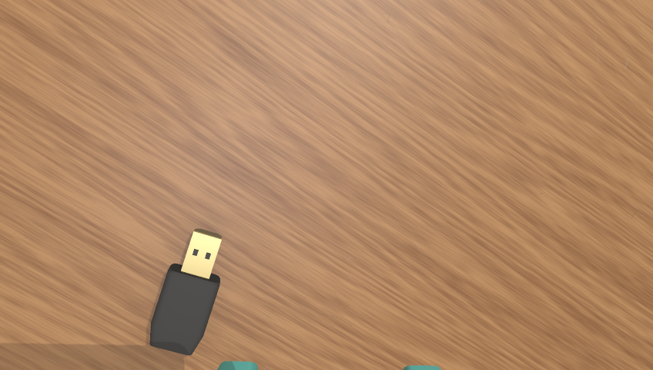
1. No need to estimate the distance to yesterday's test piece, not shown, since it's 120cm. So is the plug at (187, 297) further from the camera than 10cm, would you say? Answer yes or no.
yes
